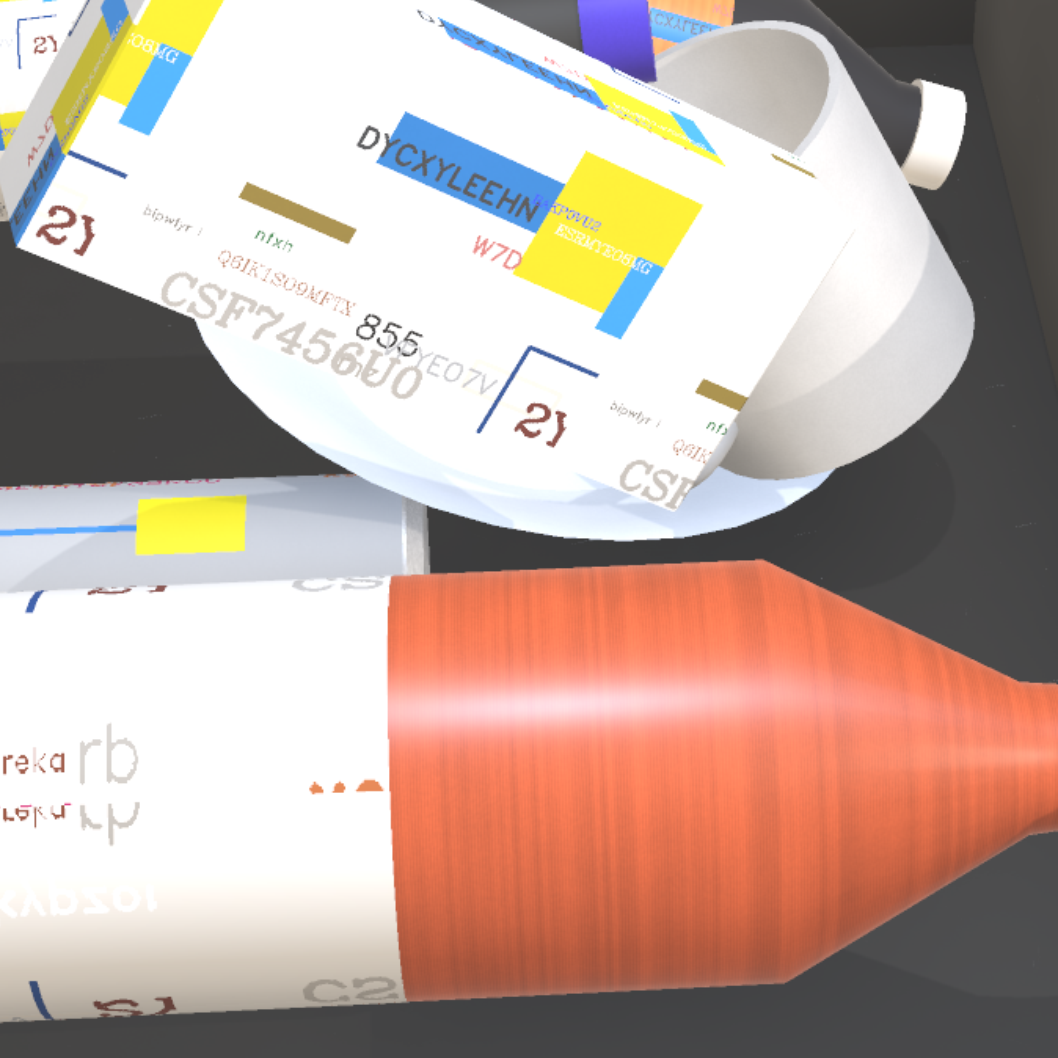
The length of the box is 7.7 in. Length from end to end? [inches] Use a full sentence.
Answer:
The overall length of the box works out to 7.7 in.
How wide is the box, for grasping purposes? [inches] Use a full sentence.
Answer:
The span of the box from edge to edge is 3.9 in.
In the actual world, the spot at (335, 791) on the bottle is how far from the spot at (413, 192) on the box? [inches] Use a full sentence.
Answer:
A straight line from the spot at (335, 791) on the bottle to the spot at (413, 192) on the box would be 6.1 in long.
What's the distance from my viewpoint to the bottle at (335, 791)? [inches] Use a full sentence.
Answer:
The range from the camera to the bottle at (335, 791) is 26.9 in.
